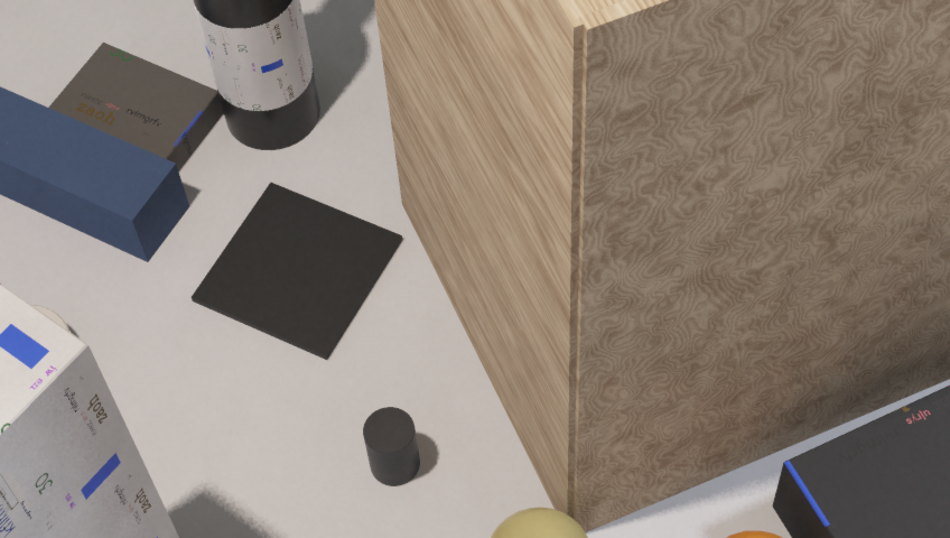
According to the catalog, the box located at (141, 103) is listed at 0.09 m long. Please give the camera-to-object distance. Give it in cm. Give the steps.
Real span = 9.0 cm (given)
Edge pixels: (79, 72), (206, 135)
Span in pixels = sqrt((206 - 79)**2 + (135 - 72)**2) = 142 px
Focal length ~ 1680 px
Distance = focal length * real span / span in pixels = 1680 * 9.0 / 142 = 106.5 cm
